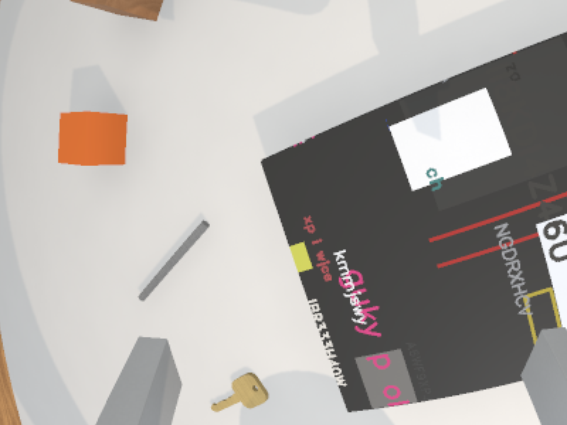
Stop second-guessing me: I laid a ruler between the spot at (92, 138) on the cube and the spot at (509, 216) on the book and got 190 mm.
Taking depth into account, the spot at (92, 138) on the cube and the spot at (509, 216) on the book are 190 mm apart.
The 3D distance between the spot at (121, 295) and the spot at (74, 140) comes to 93 mm.
